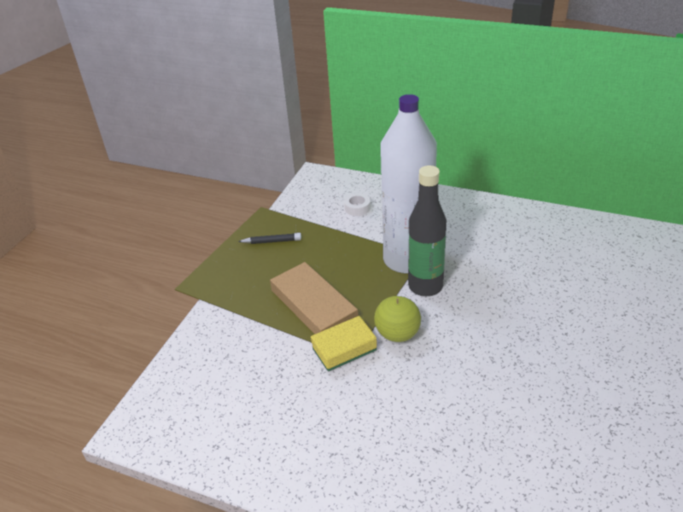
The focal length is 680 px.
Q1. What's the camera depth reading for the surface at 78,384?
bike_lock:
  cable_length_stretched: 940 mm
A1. 1836 mm

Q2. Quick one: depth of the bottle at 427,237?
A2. 1052 mm

